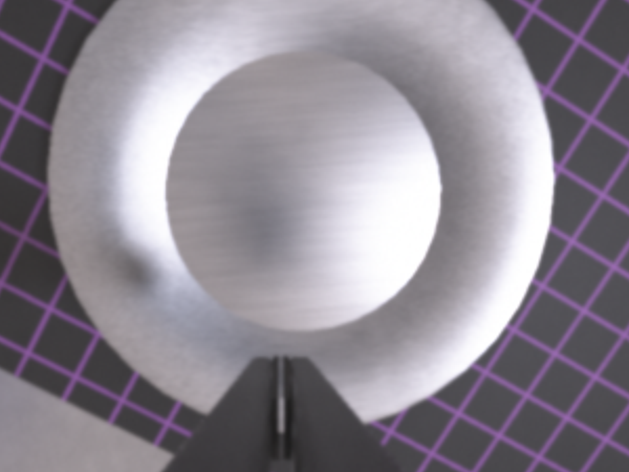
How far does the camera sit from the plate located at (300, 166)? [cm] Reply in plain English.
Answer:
The range from the camera to the plate located at (300, 166) is 28.9 cm.
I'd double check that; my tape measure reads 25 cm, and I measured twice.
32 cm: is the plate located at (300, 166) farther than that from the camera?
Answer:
no
